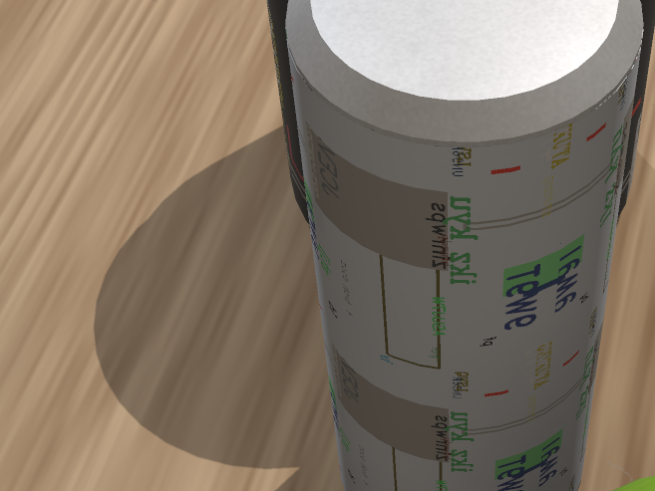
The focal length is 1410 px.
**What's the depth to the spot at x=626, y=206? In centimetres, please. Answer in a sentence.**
In camera coordinates, the spot at x=626, y=206 has a depth of 35.4 centimetres.

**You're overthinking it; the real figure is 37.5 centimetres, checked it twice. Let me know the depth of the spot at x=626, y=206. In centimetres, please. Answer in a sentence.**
The range from the camera to the spot at x=626, y=206 is 37.5 centimetres.

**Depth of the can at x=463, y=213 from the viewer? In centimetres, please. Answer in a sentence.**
In camera coordinates, the can at x=463, y=213 has a depth of 21.6 centimetres.

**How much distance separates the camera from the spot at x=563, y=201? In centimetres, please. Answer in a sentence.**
The distance between the lens and the spot at x=563, y=201 is 22 centimetres.

